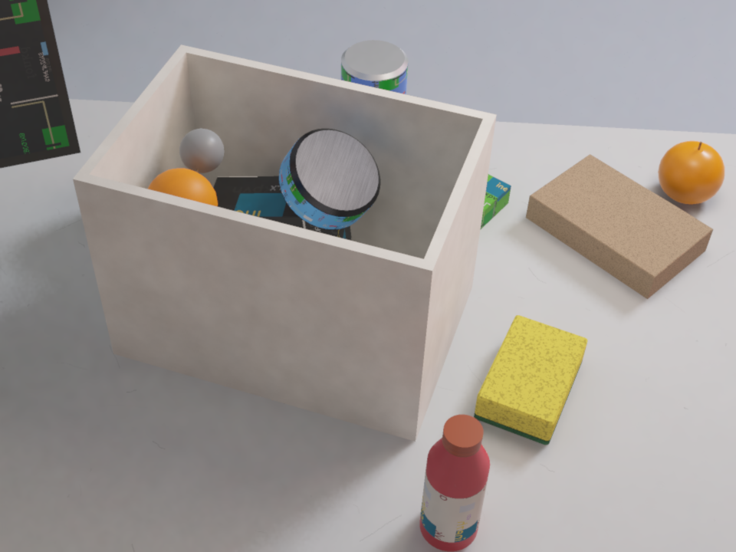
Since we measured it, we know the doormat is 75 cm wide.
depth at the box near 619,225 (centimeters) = 110
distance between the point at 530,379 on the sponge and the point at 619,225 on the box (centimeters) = 23
